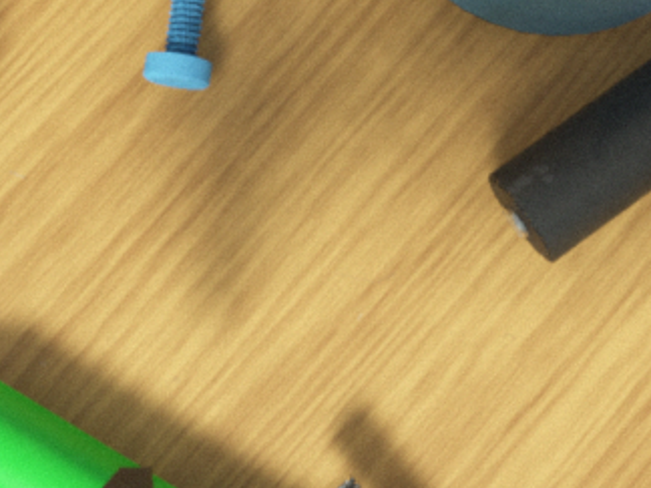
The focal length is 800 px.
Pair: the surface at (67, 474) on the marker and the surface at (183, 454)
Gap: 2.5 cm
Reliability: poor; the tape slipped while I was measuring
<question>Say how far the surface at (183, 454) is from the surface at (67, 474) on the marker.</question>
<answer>About 2.1 cm</answer>
